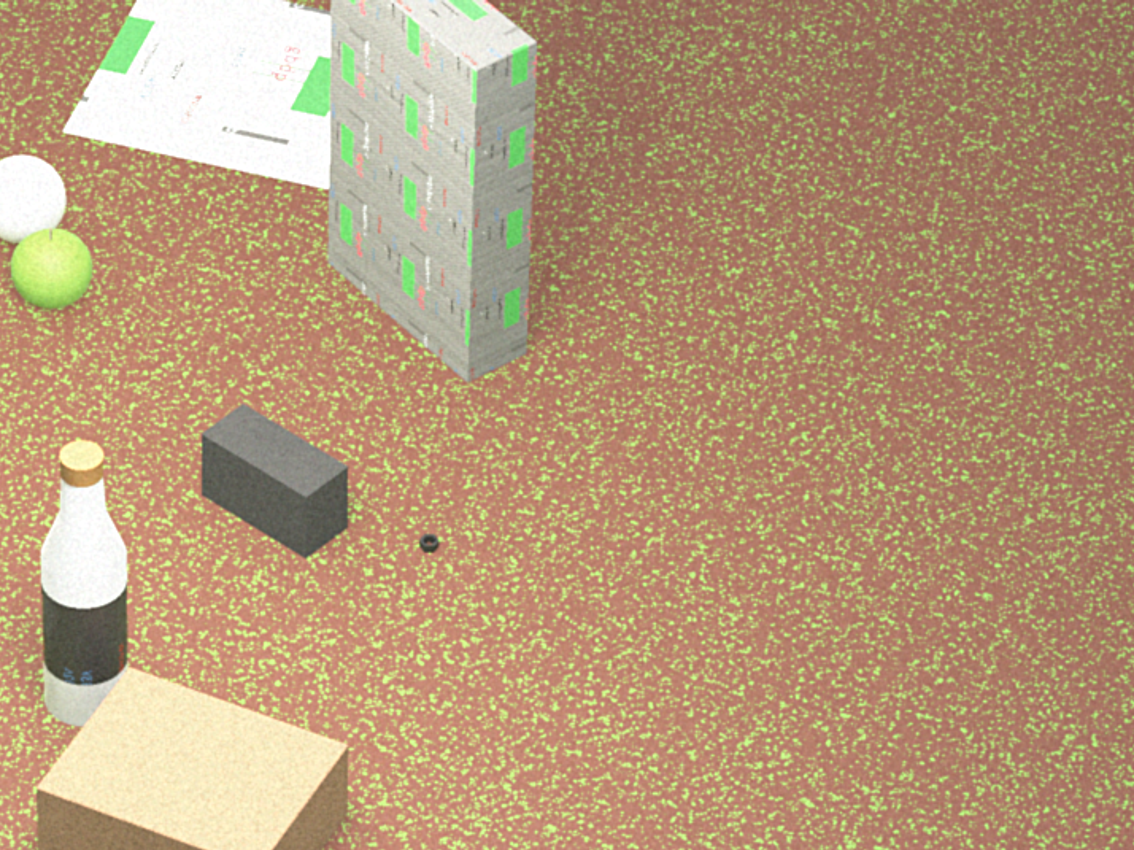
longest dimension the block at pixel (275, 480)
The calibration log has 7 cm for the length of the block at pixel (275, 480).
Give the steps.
True size ≈ 7.0 cm (given)
Answer: 7.0 cm
